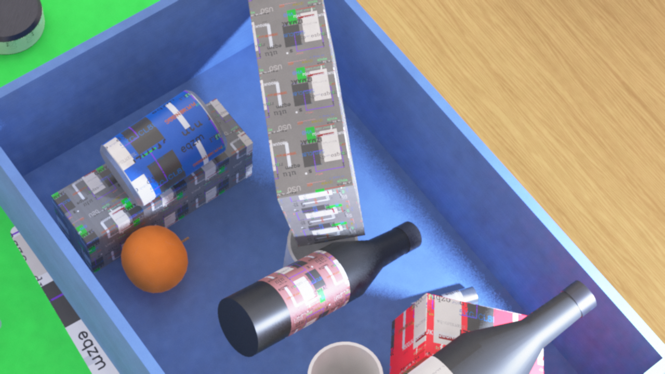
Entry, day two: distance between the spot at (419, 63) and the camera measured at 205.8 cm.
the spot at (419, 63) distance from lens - 205.8 cm
